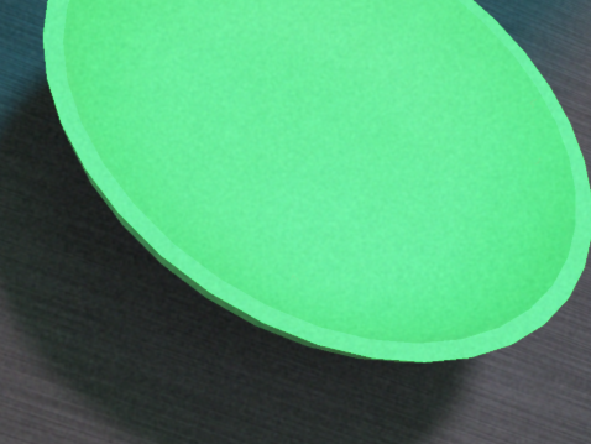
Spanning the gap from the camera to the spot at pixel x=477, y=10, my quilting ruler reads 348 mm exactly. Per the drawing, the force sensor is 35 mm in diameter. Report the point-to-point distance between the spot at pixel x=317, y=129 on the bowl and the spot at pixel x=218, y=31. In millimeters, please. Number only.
32
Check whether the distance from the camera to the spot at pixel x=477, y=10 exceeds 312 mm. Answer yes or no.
Yes.
